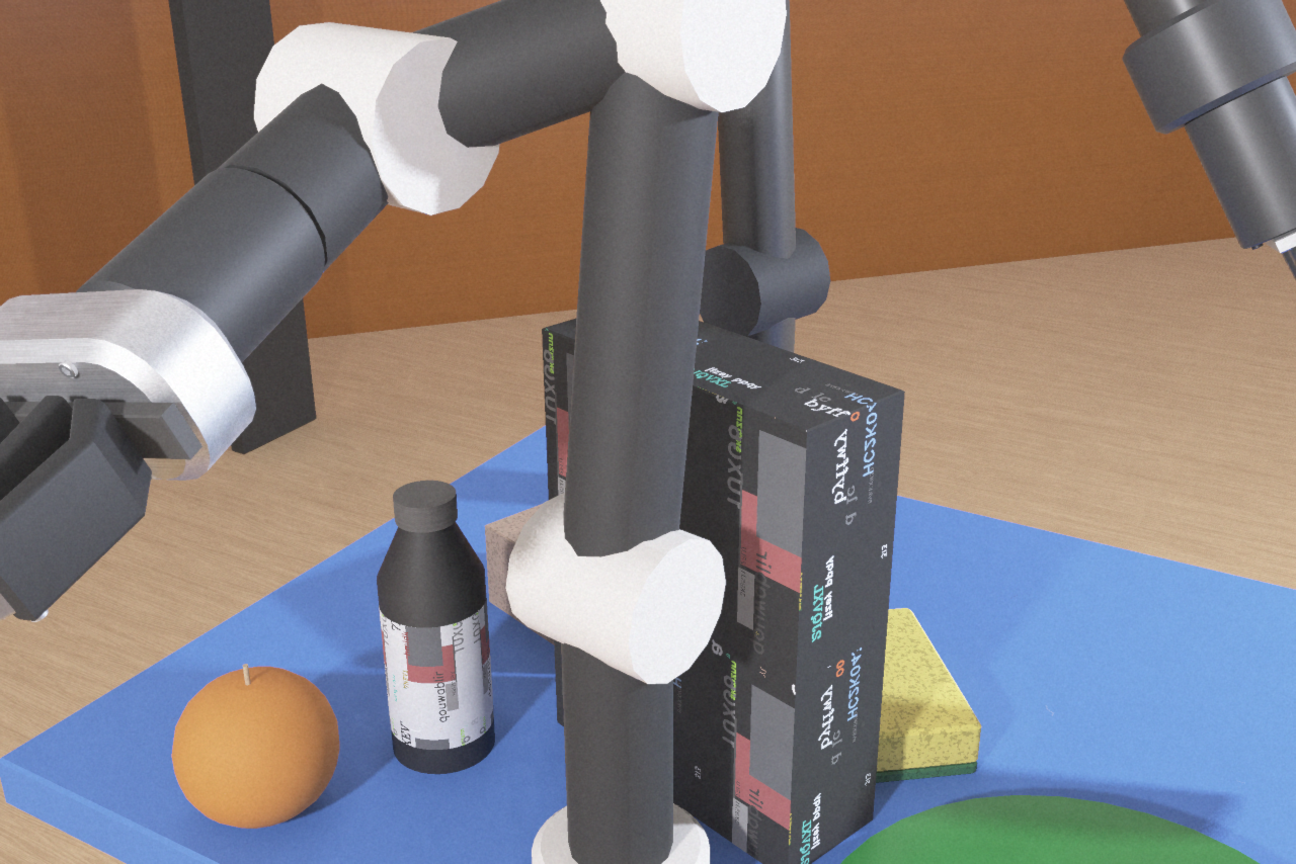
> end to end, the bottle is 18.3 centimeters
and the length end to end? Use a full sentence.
Along its longest axis, the bottle measures 18.3 centimeters.
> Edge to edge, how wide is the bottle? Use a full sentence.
The width of the bottle is 6.2 centimeters.
